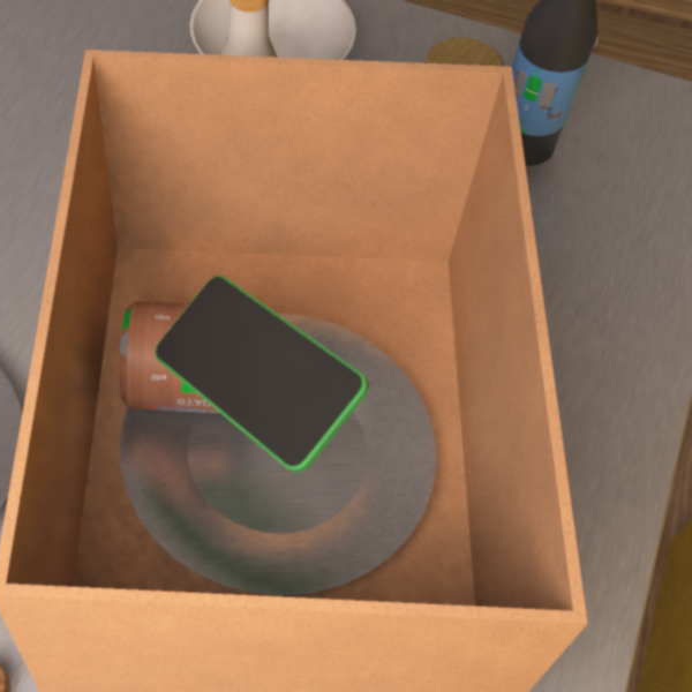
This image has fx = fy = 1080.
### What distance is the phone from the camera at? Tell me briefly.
Estimated at 71.8 cm.

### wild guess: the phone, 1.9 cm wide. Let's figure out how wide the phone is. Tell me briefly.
7.6 cm

